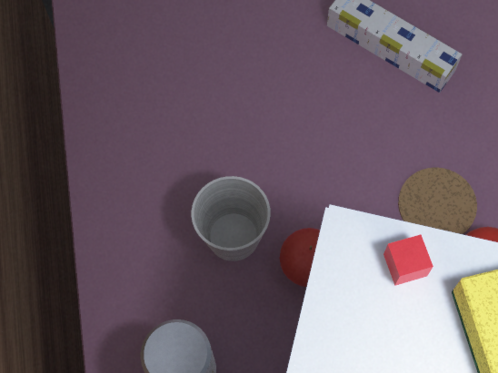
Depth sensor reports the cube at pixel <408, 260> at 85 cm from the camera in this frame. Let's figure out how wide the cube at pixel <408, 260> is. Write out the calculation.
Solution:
Distance ≈ 85.0 cm (your figure)
Endpoints: (388, 266), (427, 253)
Span in the image = √((427 - 388)² + (266 - 253)²) = 41 px
Focal length ≈ 880 px
Real span = distance · span in the image / focal length = 85.0 · 41 / 880 = 4.0 cm
